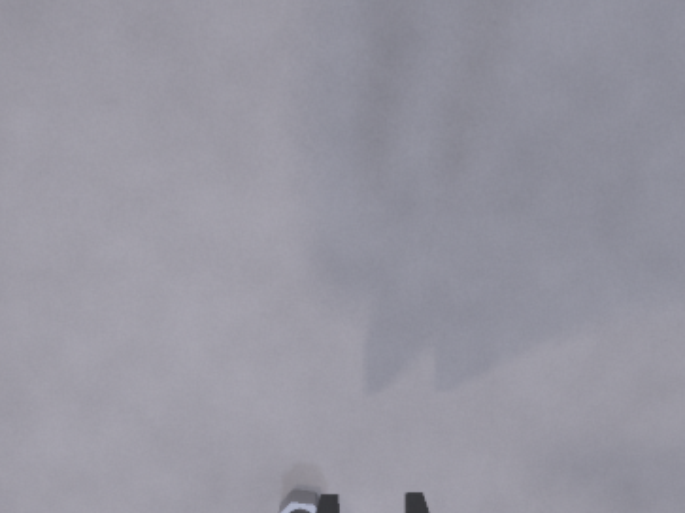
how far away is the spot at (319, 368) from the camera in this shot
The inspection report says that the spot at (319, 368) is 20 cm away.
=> 20 cm
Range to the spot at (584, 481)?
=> 21.1 cm
